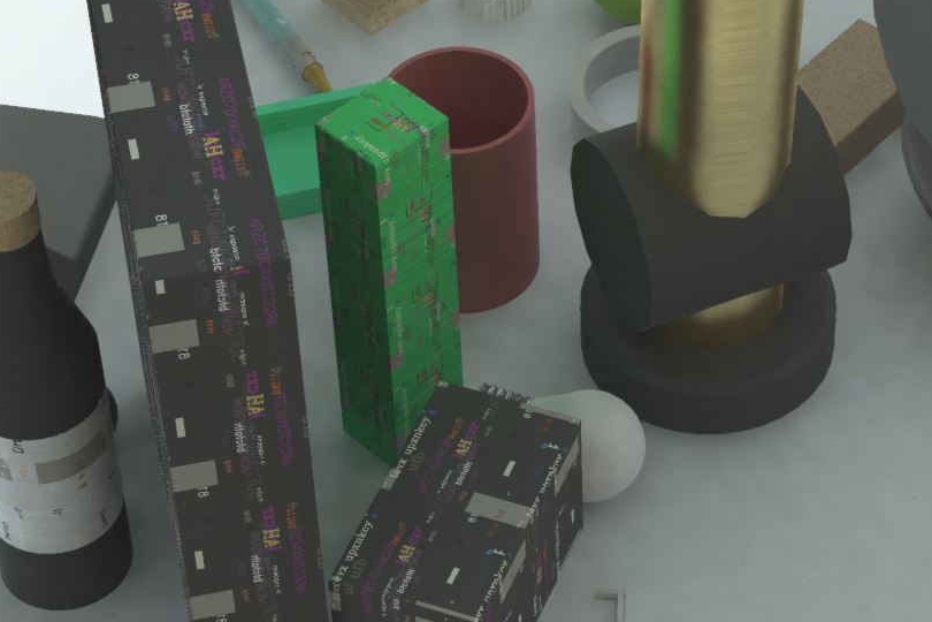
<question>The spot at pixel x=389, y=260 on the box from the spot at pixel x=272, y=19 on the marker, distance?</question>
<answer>The Euclidean distance from the spot at pixel x=389, y=260 on the box to the spot at pixel x=272, y=19 on the marker measures 0.34 metres.</answer>
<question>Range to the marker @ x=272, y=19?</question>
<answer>The distance from the camera to the marker @ x=272, y=19 is 1.82 metres.</answer>
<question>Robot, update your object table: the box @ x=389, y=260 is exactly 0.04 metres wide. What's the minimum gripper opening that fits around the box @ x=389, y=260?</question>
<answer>The box @ x=389, y=260 has a width of 0.04 metres.</answer>
